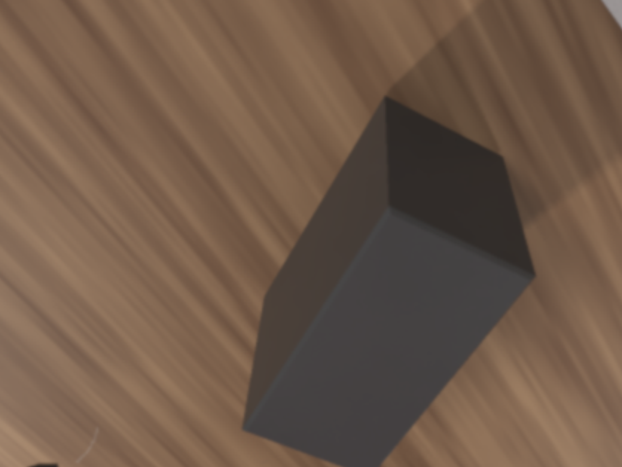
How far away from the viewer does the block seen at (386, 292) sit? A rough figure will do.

16 cm

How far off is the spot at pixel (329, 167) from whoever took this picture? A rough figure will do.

21 cm

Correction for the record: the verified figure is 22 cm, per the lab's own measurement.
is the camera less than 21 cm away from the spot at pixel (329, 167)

no

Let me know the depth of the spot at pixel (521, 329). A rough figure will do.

25 cm

